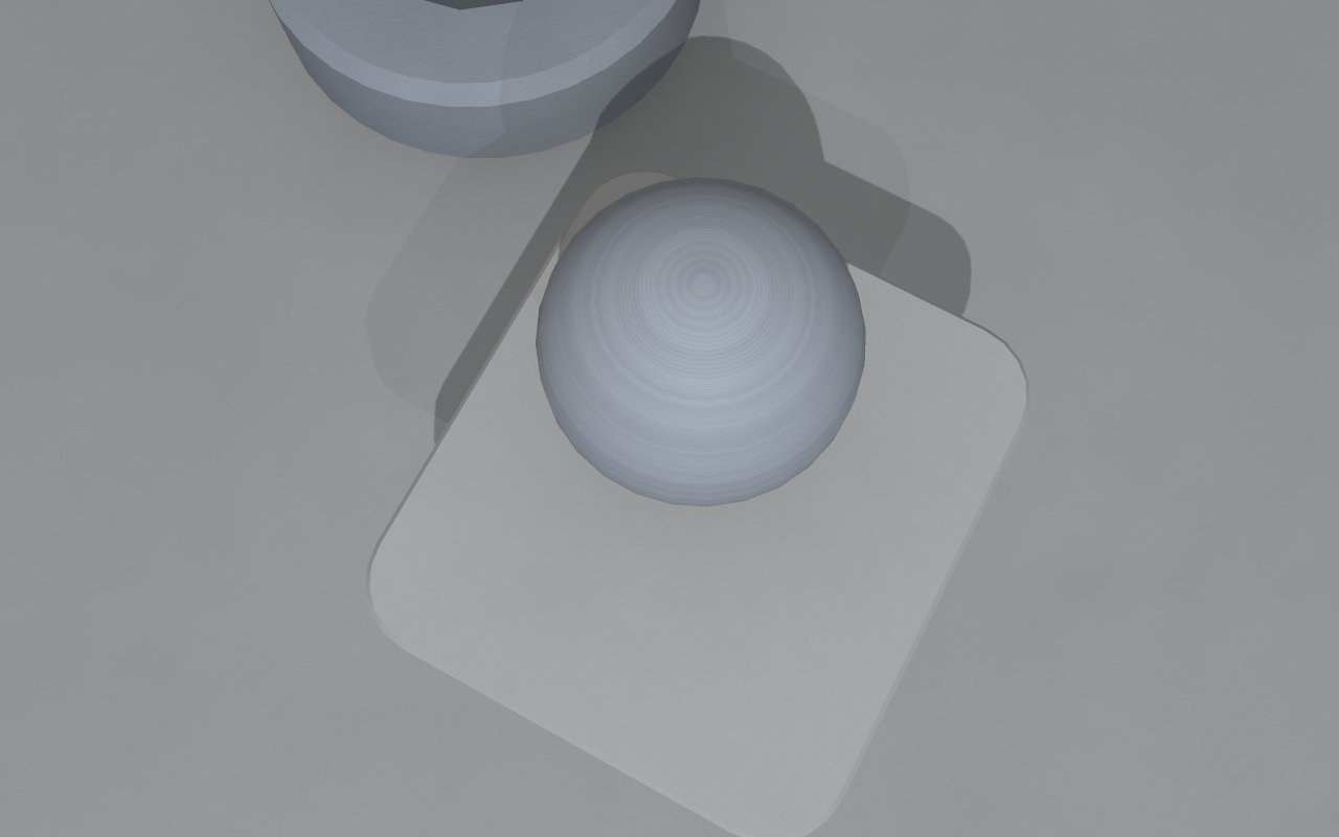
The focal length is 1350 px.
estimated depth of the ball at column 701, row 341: 20.7 cm
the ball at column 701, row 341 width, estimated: 5.4 cm
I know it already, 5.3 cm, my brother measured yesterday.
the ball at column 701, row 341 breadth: 5.3 cm
